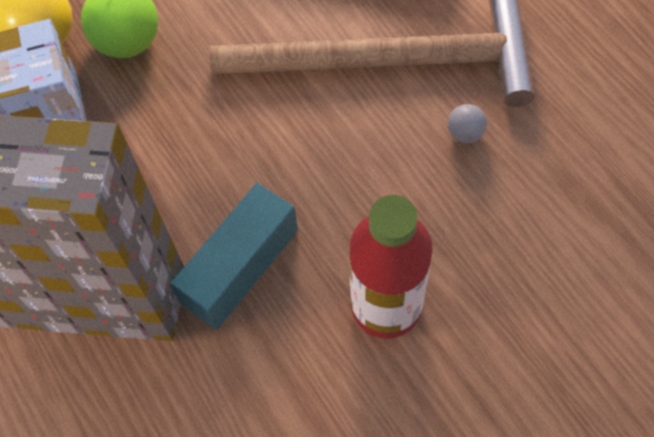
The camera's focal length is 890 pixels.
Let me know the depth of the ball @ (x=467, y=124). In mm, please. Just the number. 727
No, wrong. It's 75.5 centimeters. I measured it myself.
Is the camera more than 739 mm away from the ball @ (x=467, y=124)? yes
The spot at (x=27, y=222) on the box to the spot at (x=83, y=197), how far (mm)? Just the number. 42
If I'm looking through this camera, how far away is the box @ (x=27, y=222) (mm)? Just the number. 523
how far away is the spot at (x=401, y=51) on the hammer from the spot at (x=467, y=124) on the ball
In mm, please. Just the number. 98
